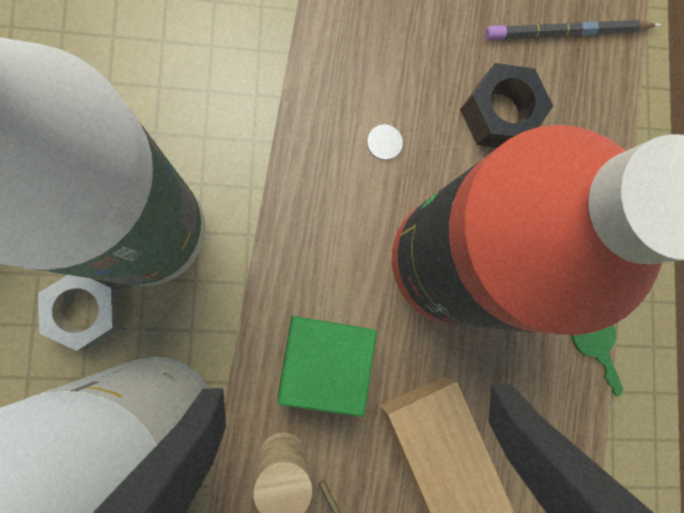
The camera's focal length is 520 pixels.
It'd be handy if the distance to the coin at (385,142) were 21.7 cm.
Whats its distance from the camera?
28.3 cm
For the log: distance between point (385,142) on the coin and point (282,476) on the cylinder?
17.3 cm
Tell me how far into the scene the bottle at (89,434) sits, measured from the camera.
12.9 cm
